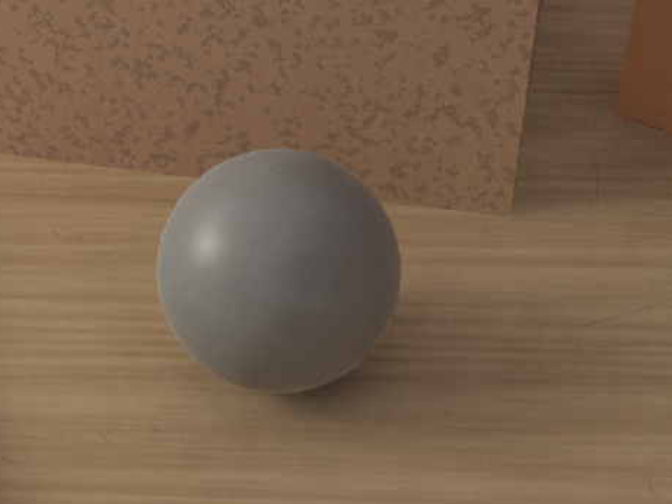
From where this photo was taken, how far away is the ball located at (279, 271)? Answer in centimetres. The depth is 23 centimetres.
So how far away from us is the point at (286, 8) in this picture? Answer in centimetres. About 29.8 centimetres.
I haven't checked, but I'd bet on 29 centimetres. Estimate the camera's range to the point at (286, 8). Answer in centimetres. The camera is 29.8 centimetres from the point at (286, 8).
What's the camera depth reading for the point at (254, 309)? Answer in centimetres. Roughly 23.1 centimetres.
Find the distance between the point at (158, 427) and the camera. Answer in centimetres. The camera is 25.7 centimetres from the point at (158, 427).
